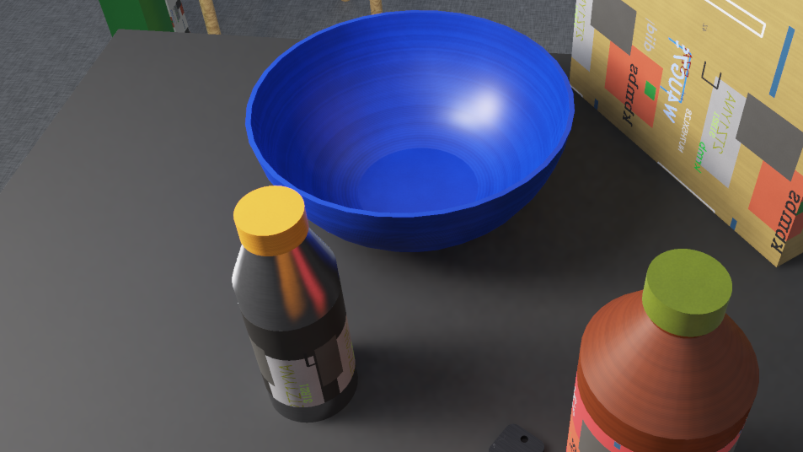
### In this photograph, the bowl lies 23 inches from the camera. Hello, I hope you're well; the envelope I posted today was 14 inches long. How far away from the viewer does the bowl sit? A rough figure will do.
23 inches

